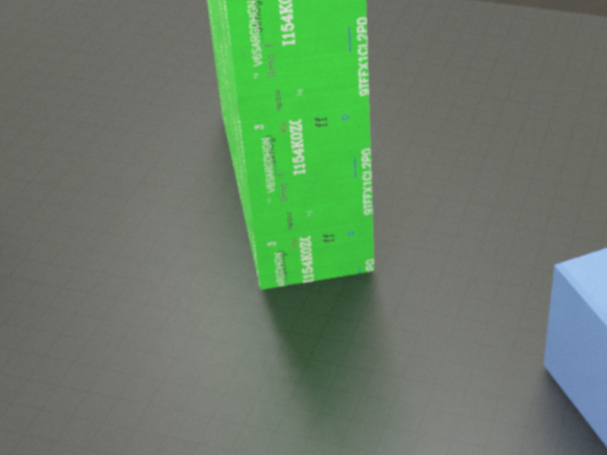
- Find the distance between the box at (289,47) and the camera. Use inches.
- I'd say 18.7 in.
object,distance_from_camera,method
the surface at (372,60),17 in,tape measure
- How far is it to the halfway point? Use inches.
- That would be 8.5 in.
